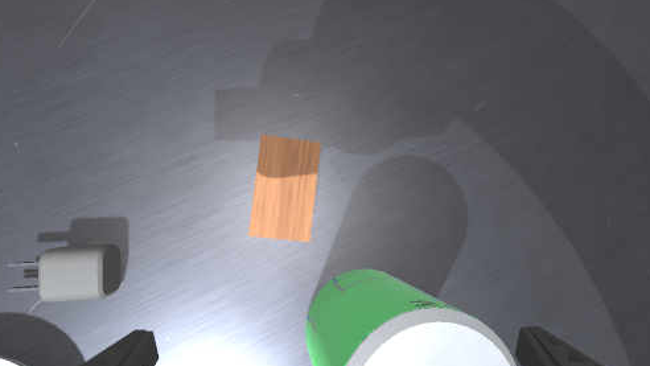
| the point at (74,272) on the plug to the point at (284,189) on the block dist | 4 inches |
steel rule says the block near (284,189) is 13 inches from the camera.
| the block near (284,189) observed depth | 13 inches |
